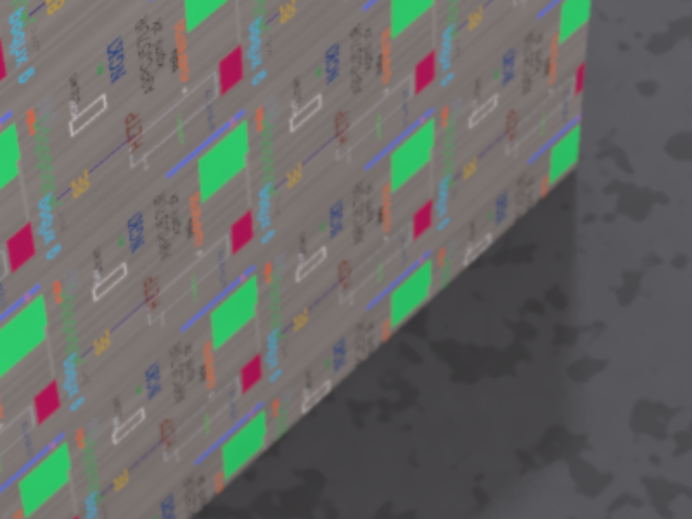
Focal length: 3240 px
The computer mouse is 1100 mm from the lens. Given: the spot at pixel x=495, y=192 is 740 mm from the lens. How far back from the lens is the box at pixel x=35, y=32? 542 mm
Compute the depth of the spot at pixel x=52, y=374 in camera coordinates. 624 mm
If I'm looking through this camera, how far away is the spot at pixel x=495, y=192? 740 mm
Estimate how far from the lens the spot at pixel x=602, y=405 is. 733 mm
